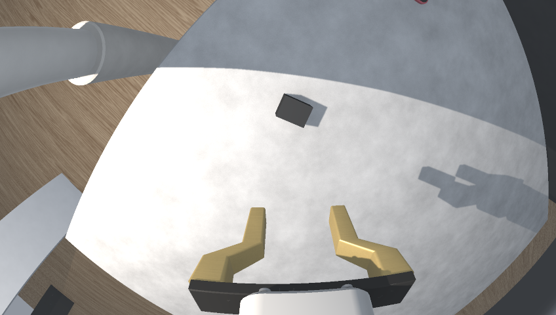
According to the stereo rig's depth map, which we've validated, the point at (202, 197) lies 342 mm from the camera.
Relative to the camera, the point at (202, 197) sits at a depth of 342 mm.
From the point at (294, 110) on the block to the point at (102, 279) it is 2163 mm.
